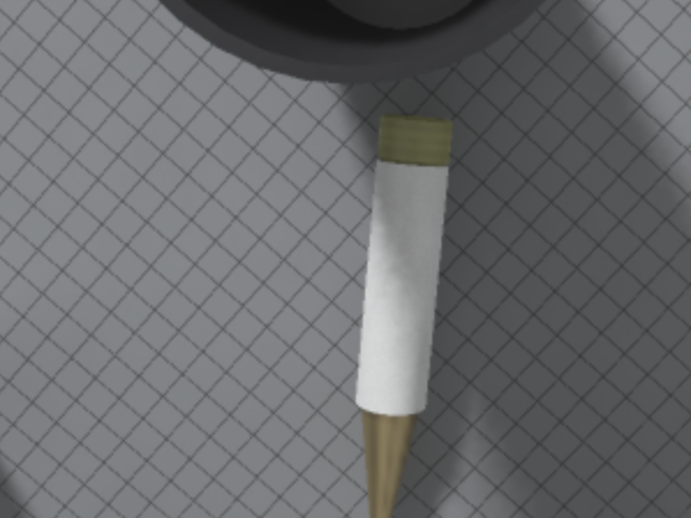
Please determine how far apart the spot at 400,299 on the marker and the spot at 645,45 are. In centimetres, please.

approx. 9.3 cm

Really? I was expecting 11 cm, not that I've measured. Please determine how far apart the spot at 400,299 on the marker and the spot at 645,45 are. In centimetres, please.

approx. 9.3 cm

